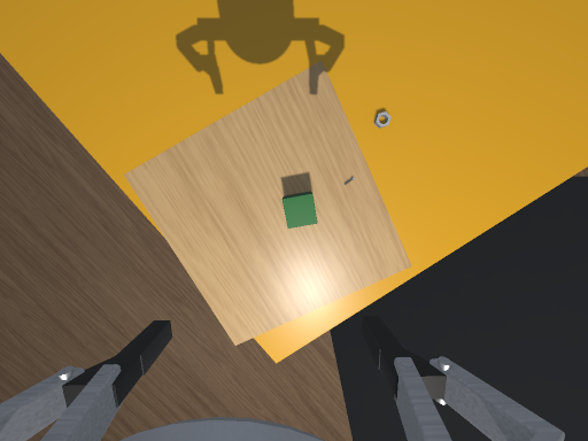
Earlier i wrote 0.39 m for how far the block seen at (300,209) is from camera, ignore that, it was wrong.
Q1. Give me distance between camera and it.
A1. Estimated at 0.327 m.

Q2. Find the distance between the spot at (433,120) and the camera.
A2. 0.341 m from the camera.

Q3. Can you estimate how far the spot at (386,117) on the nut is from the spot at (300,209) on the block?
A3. Approximately 0.186 m.

